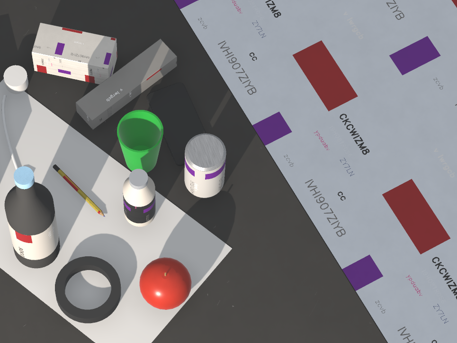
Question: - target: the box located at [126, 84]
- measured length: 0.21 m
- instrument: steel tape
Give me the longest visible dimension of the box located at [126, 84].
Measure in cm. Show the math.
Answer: Real size ≈ 21.0 cm (given)
So the length is 21.0 cm.
